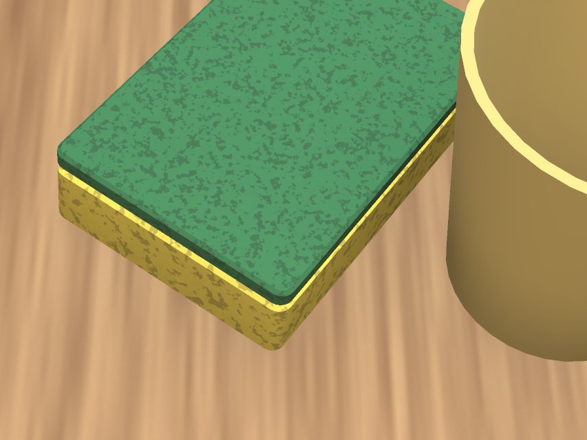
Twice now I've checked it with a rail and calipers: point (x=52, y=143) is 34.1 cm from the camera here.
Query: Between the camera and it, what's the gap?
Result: 34.1 cm.
